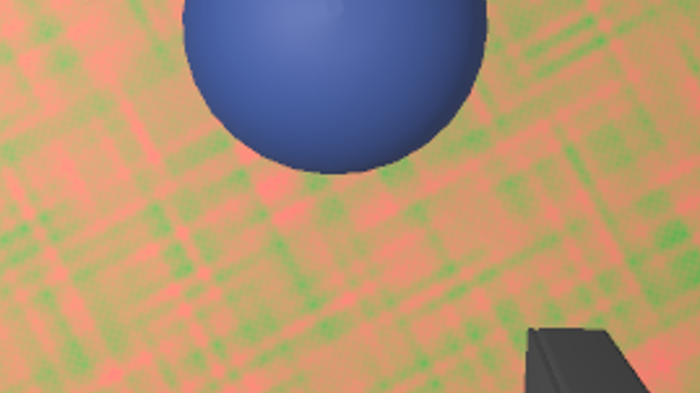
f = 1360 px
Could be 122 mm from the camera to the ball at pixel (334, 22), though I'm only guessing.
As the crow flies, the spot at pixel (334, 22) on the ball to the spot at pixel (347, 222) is 80 mm.
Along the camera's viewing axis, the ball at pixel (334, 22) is 265 mm out.
